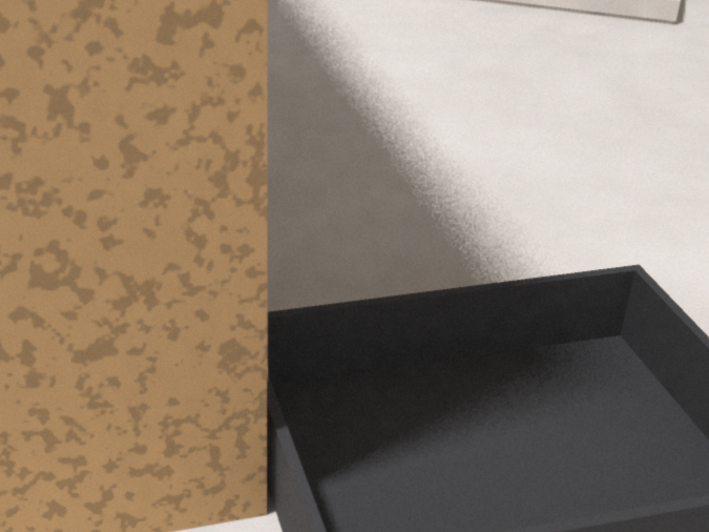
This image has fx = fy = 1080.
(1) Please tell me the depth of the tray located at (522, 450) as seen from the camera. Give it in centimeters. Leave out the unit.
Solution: 26.1
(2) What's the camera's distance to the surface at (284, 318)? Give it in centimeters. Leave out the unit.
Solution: 26.7
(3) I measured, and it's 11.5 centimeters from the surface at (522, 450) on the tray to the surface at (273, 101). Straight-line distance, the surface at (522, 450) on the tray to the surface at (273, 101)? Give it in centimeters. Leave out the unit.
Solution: 11.5
